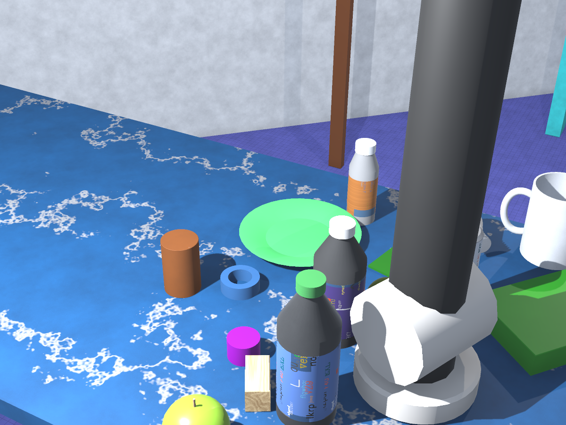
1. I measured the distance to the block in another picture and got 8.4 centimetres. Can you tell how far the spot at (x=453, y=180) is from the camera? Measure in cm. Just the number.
71.5
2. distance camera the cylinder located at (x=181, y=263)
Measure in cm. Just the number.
99.9
